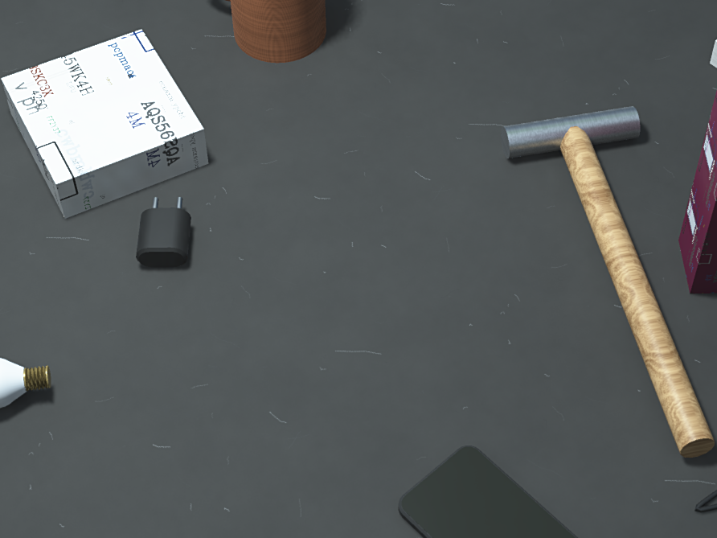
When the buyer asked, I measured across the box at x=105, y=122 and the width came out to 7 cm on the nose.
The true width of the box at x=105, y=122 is 7 cm.
